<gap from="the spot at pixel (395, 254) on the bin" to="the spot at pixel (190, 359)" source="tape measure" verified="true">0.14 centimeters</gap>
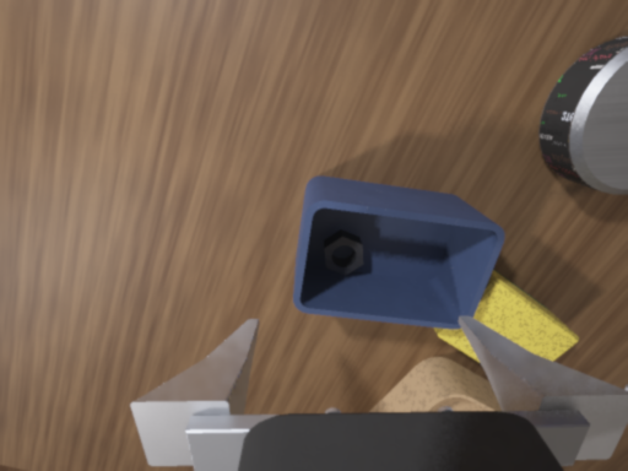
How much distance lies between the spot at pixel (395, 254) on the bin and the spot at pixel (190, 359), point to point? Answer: I think there's been a mix-up: it looks like 19.1 centimeters, not 0.14 centimeters.
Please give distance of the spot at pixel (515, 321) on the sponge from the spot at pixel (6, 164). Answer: Around 34.9 centimeters.
